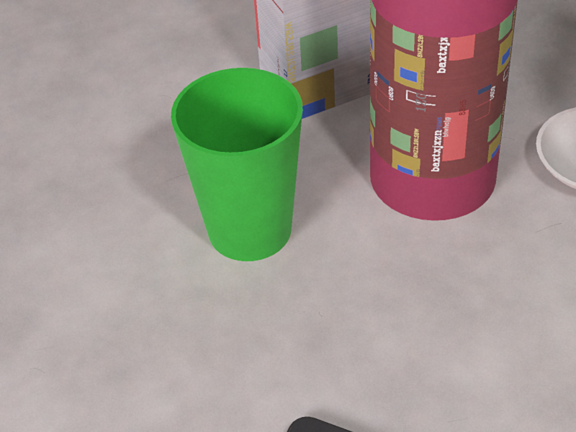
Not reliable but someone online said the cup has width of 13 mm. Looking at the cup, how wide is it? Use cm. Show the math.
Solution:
Distance from the camera ~ 69.8 cm
Opposite edges: (191, 180), (299, 145)
Span in pixels = sqrt((299 - 191)**2 + (180 - 145)**2) = 114 px
Focal length ~ 1140 px
Physical span = distance from the camera * span in pixels / focal length = 69.8 * 114 / 1140 = 7.0 cm
